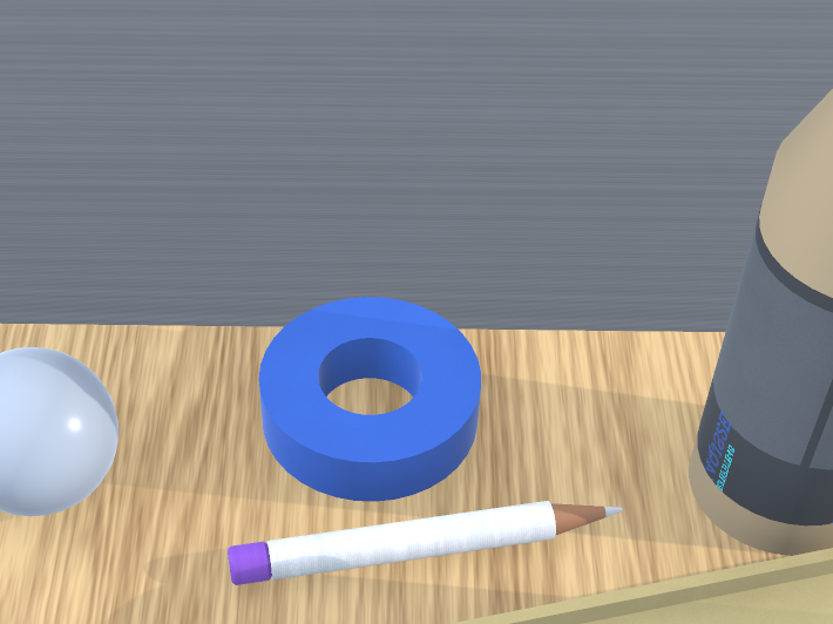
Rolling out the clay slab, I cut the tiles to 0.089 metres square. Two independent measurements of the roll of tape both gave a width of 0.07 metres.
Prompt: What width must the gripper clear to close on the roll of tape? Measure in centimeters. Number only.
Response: 7

